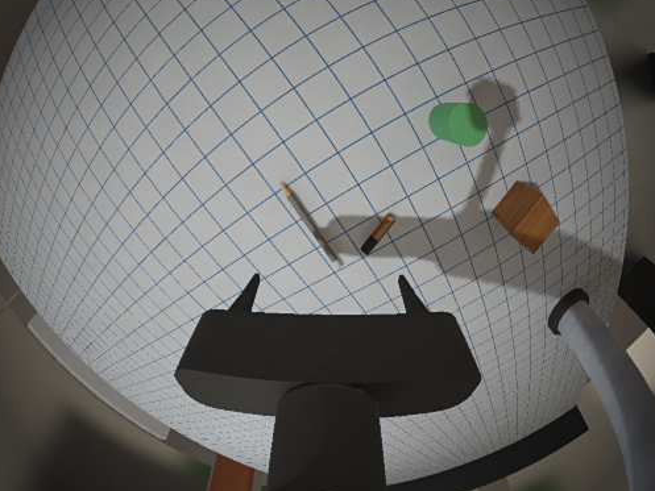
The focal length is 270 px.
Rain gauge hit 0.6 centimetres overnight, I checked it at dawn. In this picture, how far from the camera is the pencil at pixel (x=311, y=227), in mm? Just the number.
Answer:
245
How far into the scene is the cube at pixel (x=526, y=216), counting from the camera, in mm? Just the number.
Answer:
194
